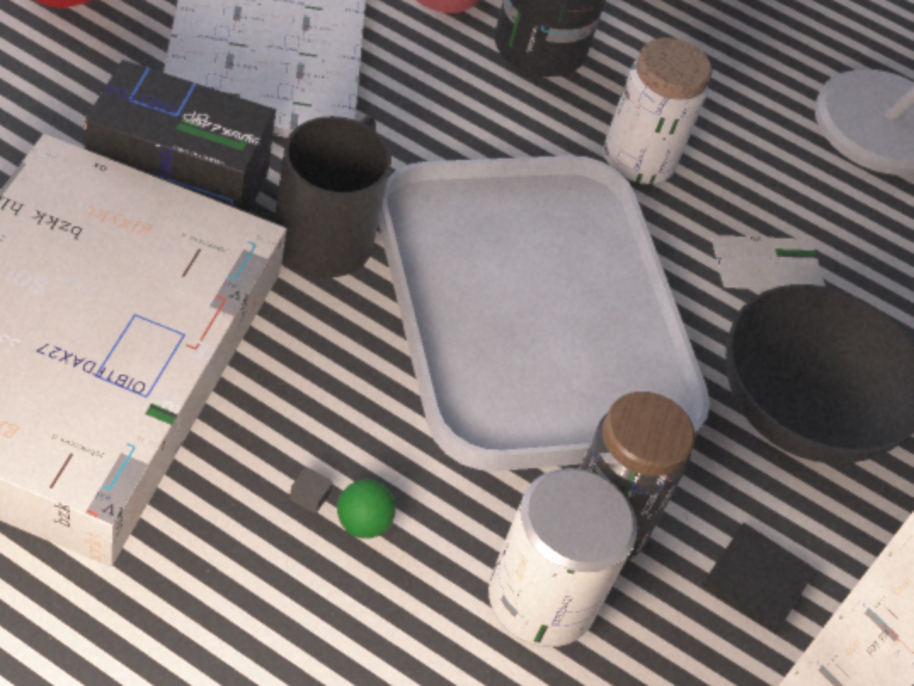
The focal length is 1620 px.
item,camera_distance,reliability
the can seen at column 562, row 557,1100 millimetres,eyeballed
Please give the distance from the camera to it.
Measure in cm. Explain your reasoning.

Actual size ≈ 7.1 cm
Edge pixels: (509, 531), (612, 583)
Size in the image = sqrt((612 - 509)^2 + (583 - 531)^2) = 115 px
Depth = focal length * actual size / size in the image = 1620 * 7.1 / 115 = 100.0 cm
